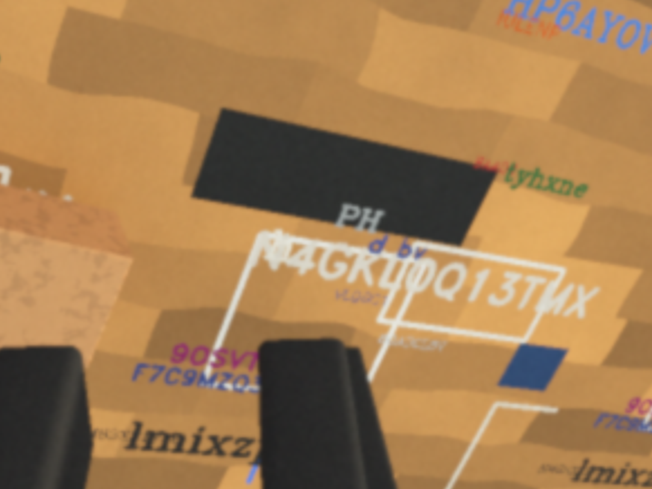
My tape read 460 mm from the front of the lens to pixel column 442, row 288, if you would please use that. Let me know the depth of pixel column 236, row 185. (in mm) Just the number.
399

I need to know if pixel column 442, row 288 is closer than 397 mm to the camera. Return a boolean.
False

